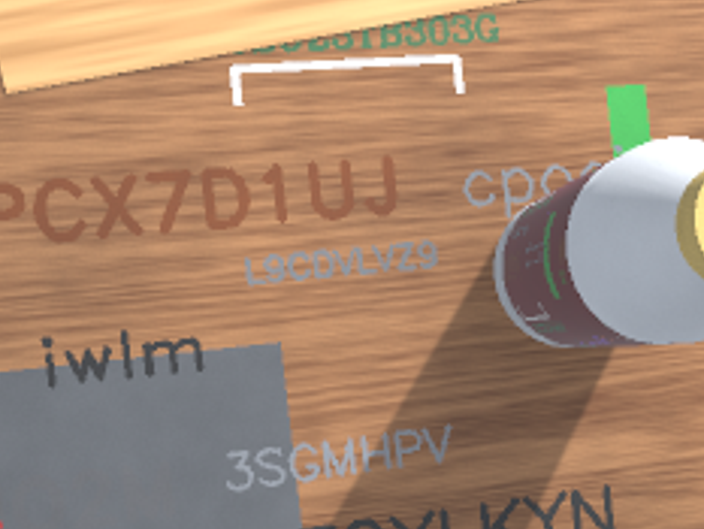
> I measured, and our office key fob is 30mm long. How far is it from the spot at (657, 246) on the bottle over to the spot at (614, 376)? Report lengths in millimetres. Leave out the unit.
150
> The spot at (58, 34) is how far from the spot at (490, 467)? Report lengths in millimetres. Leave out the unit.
195
